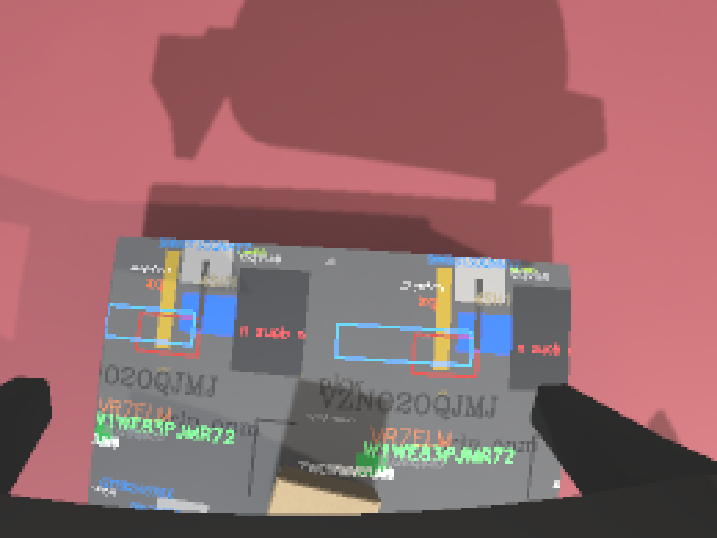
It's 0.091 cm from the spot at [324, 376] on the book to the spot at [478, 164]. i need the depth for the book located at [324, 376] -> 0.154 m
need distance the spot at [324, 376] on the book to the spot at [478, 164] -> Roughly 0.091 m. The 0.091 cm figure must have the wrong number or unit.
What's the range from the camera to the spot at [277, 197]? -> 0.187 m
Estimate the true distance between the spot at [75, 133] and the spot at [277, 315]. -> 0.109 m
